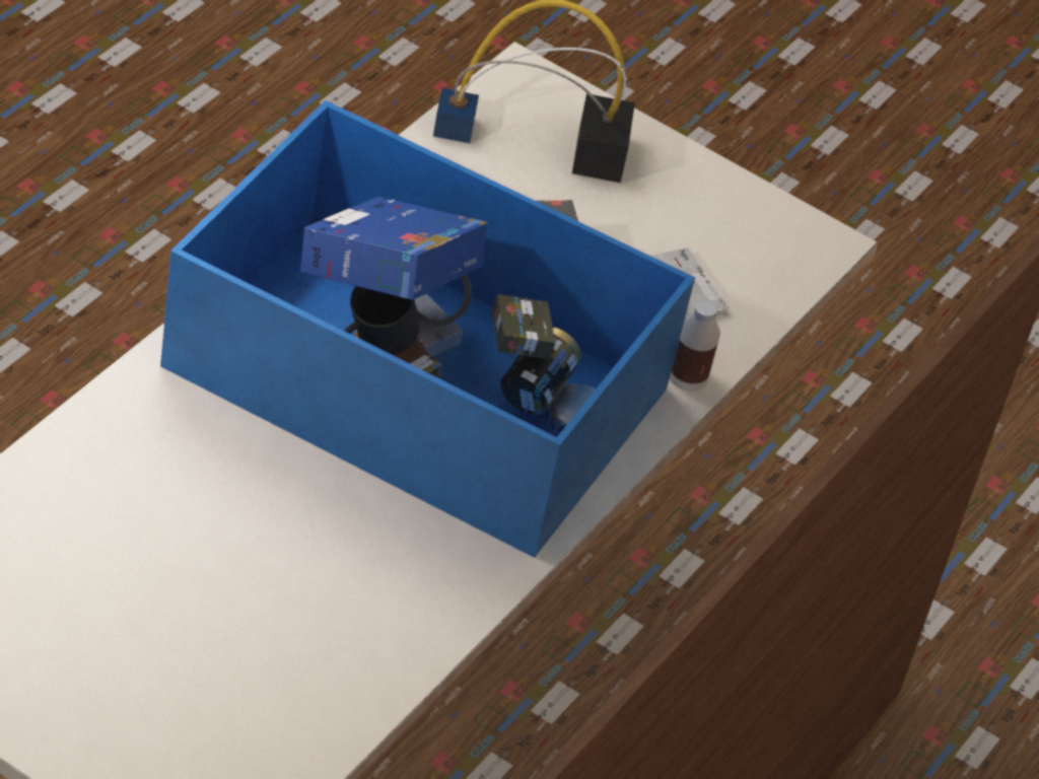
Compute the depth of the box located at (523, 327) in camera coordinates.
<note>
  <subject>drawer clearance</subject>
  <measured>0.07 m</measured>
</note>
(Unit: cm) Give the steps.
Real span ≈ 8.3 cm
Edge pixels: (493, 322), (552, 331)
Apparent span = √((552 - 493)² + (331 - 322)²) = 60 px
Focal length ≈ 3140 px
Distance from the camera = focal length · real span / apparent span = 3140 · 8.3 / 60 = 434.4 cm
